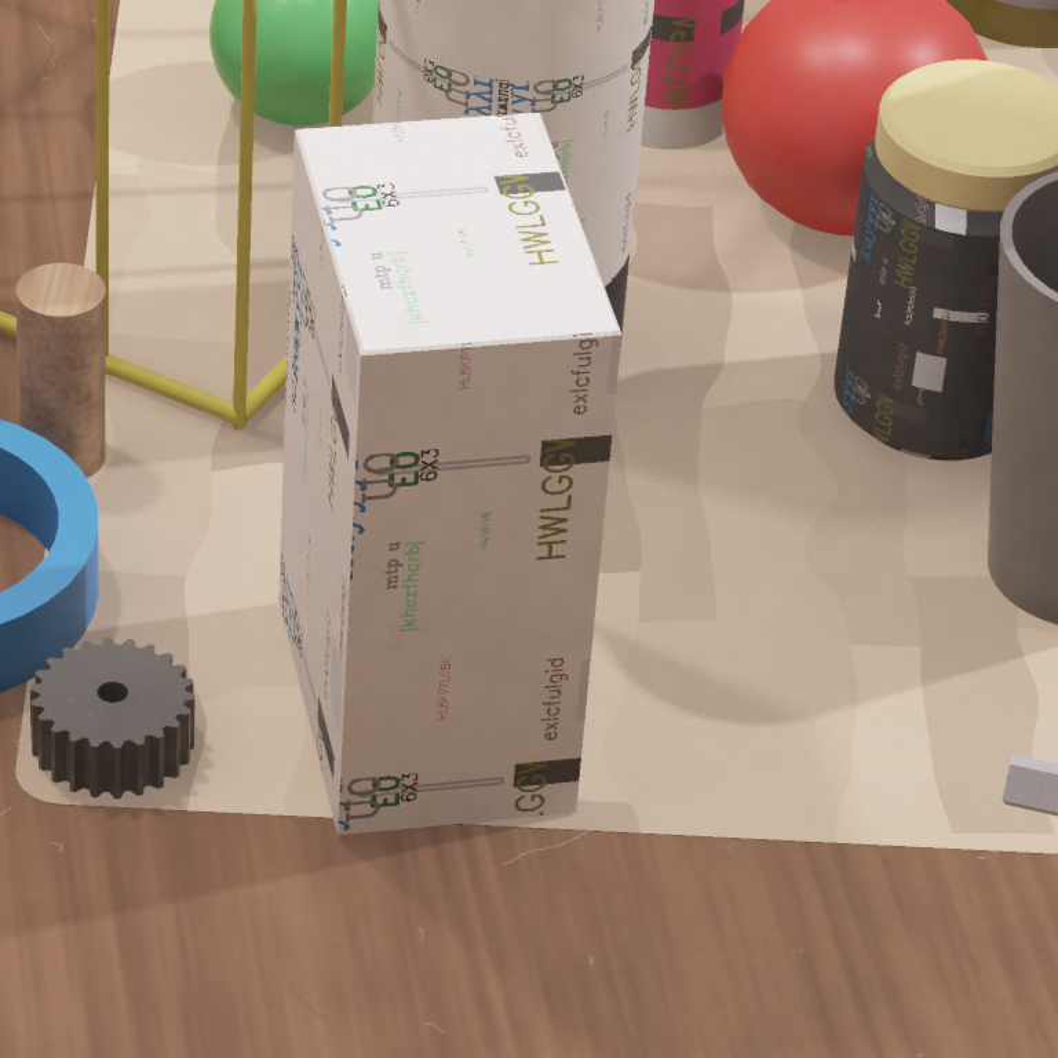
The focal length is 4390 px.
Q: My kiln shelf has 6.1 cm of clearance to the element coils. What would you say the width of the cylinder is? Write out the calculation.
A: Depth ~ 121.4 cm
Edges: (17, 370), (105, 370)
Apparent size = 105 - 17 = 88 px
True size = depth * apparent size / focal length = 121.4 * 88 / 4390 = 2.4 cm
